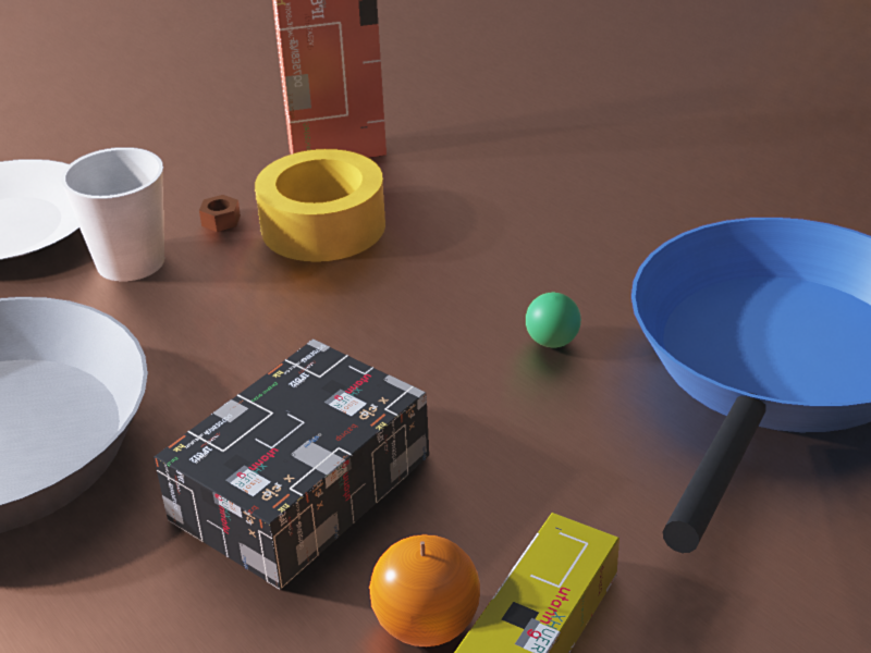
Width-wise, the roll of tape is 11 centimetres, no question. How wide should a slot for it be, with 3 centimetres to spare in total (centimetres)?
14 centimetres
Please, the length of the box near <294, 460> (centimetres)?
17 centimetres
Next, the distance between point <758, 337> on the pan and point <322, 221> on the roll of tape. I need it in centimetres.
38 centimetres
